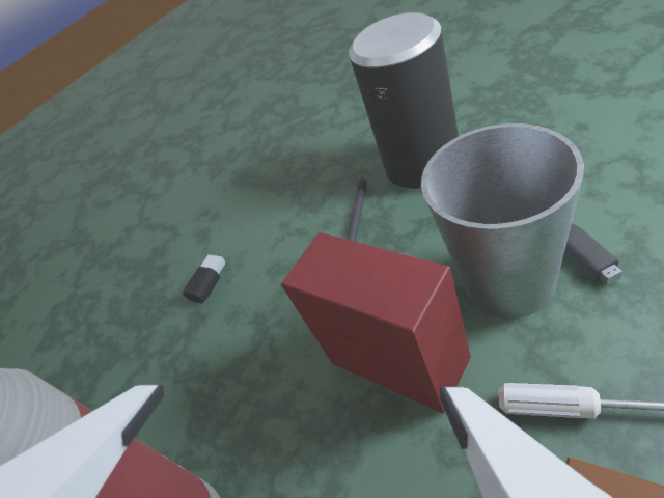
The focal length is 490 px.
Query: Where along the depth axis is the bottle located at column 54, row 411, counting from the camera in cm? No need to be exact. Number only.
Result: 19
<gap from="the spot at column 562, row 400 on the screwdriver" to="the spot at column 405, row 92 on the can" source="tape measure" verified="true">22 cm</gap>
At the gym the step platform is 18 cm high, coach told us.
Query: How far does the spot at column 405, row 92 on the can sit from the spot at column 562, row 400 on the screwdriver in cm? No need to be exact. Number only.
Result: 22
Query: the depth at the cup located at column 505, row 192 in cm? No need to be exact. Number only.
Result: 31
